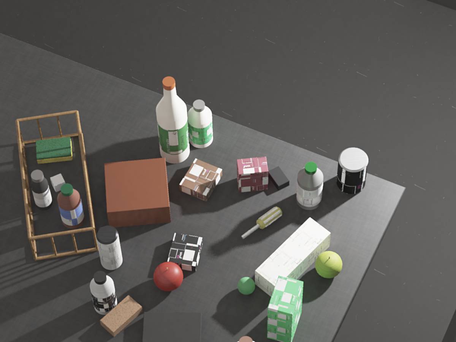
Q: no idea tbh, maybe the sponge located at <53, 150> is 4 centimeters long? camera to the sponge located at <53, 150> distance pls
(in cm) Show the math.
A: Actual size ≈ 9.1 cm
Edges: (36, 152), (71, 148)
Size in pixels = √((71 − 36)² + (152 − 148)²) = 35 px
Focal length ≈ 1320 px
Distance from the camera = focal length × actual size / size in pixels = 1320 × 9.1 / 35 = 343.2 cm
